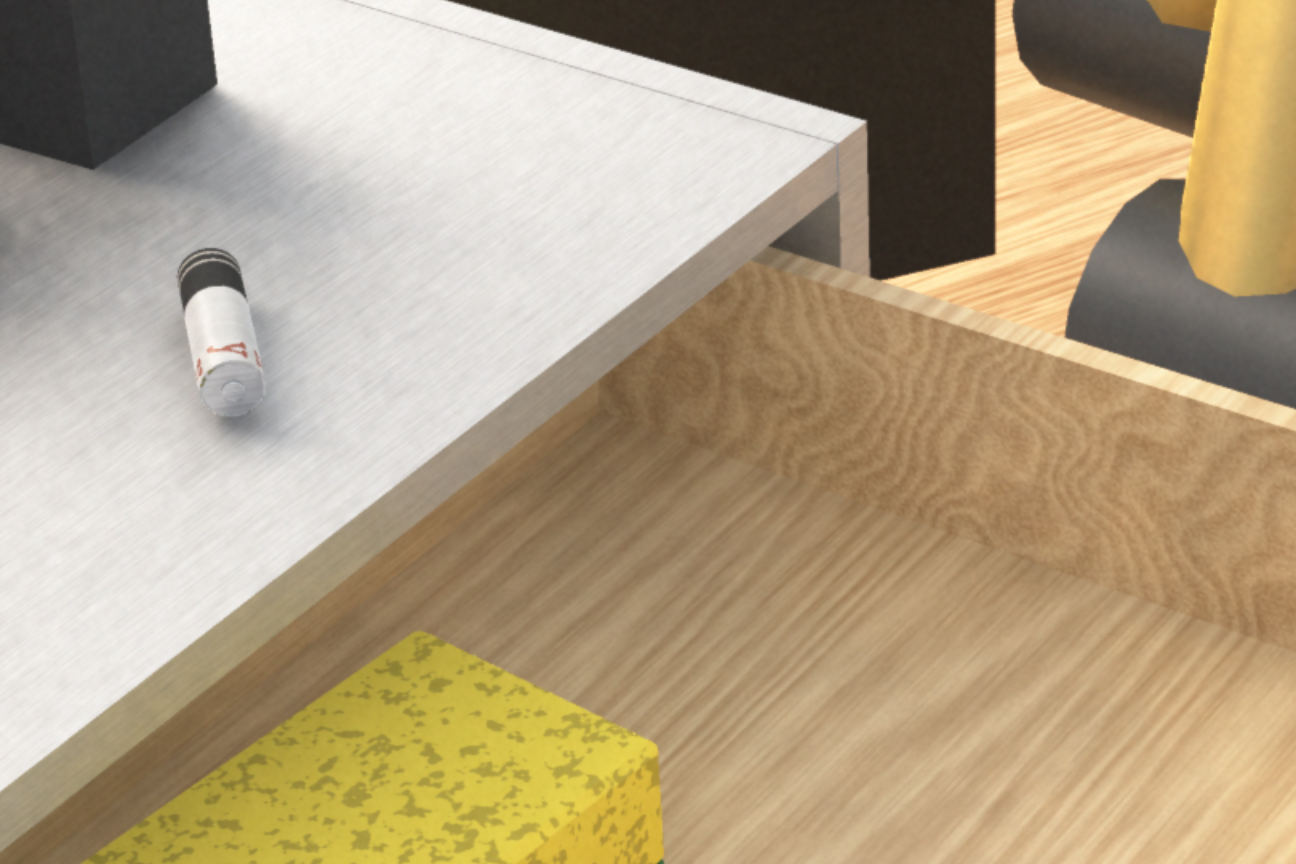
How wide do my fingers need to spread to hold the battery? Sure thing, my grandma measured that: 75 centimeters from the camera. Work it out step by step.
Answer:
Distance = 75.0 cm (as stated)
Edges: (189, 339), (251, 325)
Size in pixels = √((251 − 189)² + (339 − 325)²) = 64 px
Focal length ≈ 3750 px
Actual size = distance × size in pixels ÷ focal length = 75.0 × 64 ÷ 3750 = 1.3 cm
